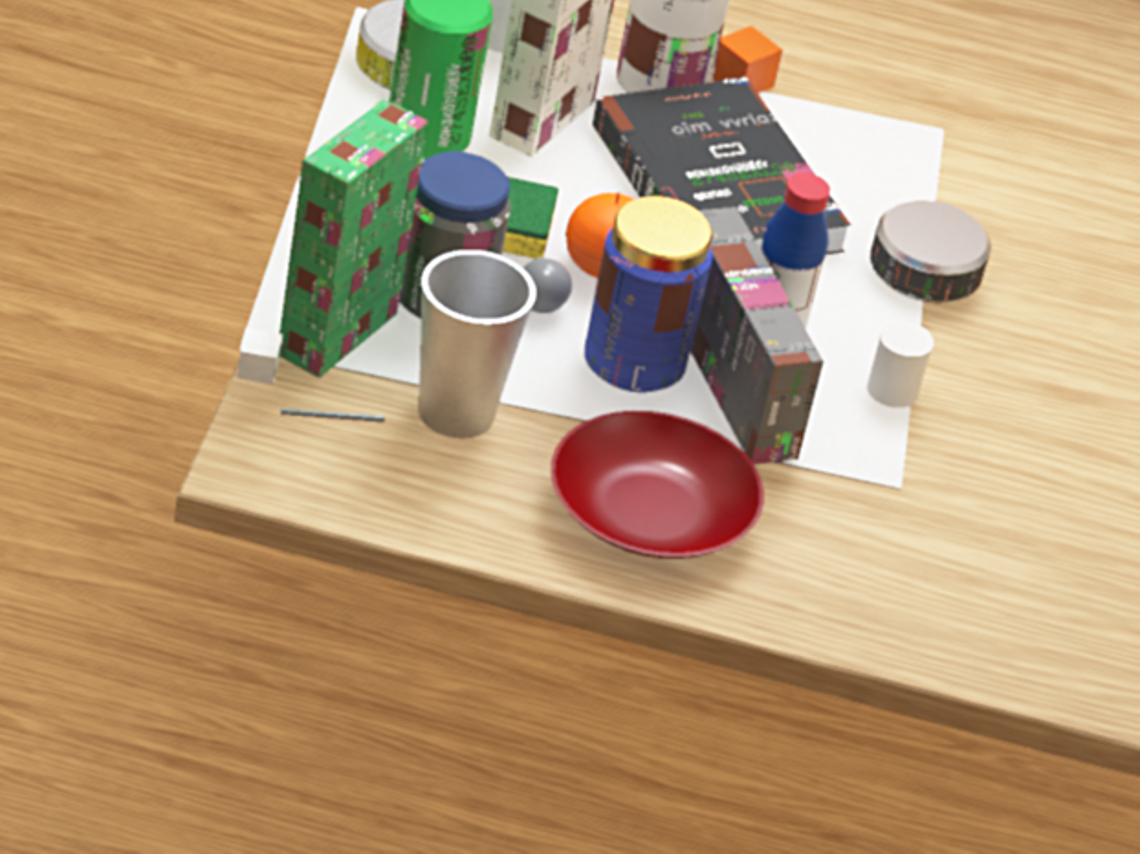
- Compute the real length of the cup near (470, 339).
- about 0.13 m
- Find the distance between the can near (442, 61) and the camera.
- about 2.71 m
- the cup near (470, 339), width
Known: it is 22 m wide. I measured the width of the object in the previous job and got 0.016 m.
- It looks closer to 0.07 m, so I'd double-check that 22 m.
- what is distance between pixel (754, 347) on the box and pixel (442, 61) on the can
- about 0.35 m
